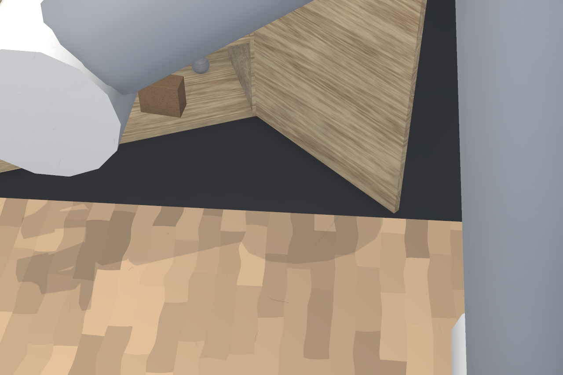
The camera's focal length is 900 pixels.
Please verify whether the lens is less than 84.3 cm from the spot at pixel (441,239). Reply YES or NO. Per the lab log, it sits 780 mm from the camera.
YES

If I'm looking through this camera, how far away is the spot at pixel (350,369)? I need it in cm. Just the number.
69

